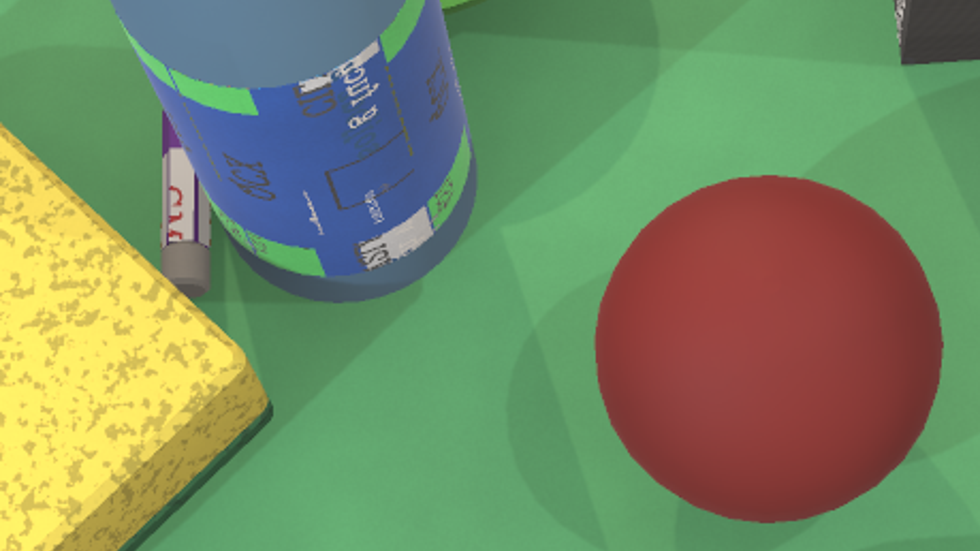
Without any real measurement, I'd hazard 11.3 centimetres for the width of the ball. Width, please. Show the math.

Distance ~ 44.7 cm
Edge pixels: (605, 294), (931, 403)
Size in the image = sqrt((931 - 605)**2 + (403 - 294)**2) = 344 px
Focal length ~ 2400 px
Real size = distance * size in the image / focal length = 44.7 * 344 / 2400 = 6.4 cm
